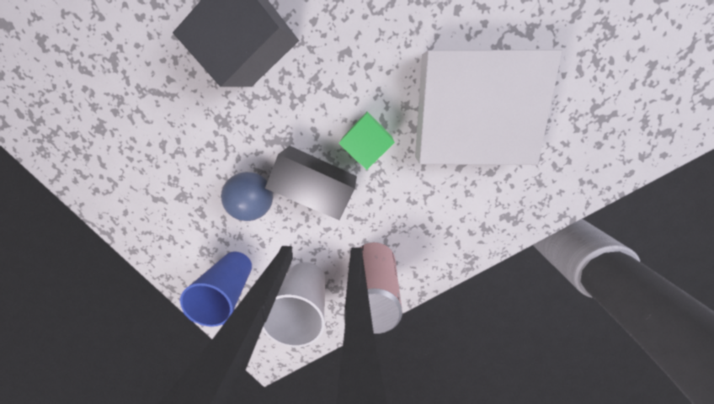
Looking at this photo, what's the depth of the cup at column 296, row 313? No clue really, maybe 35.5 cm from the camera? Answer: around 46.3 cm
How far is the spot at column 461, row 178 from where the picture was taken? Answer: around 42.5 cm
